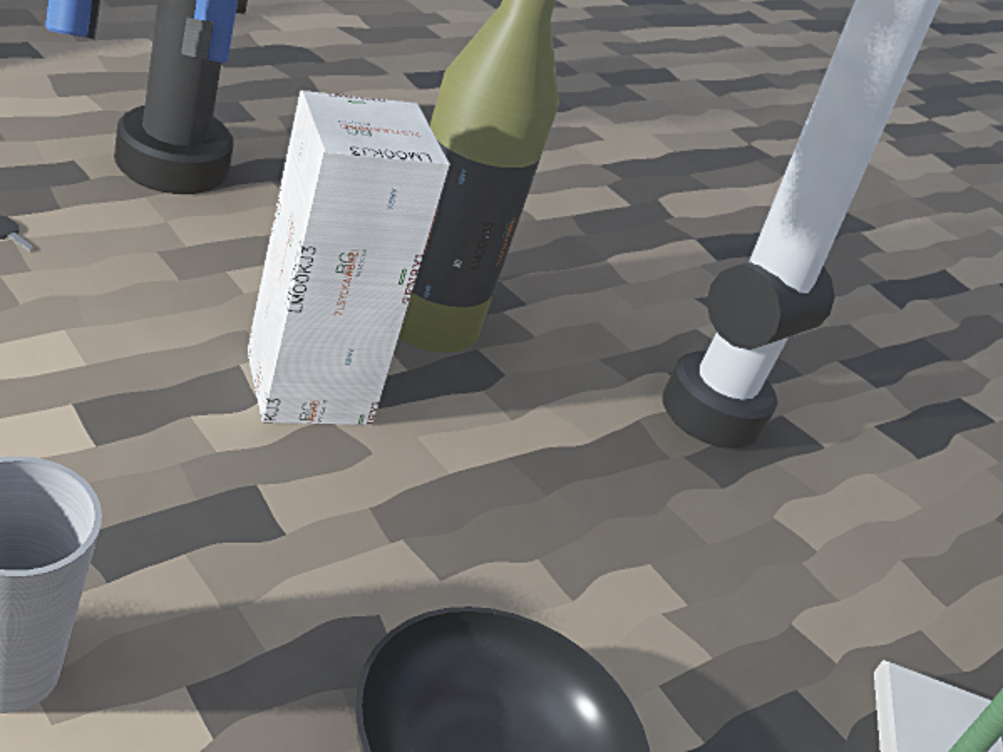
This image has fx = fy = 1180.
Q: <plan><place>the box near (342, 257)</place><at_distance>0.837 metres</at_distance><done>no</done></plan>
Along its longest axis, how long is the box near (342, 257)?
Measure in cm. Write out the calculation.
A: Distance from the camera ≈ 71.0 cm
Endpoints: (314, 423), (380, 99)
Apparent size = √((380 - 314)² + (423 - 99)²) = 331 px
Actual size = distance from the camera × apparent size / focal length = 71.0 × 331 / 1180 = 19.9 cm
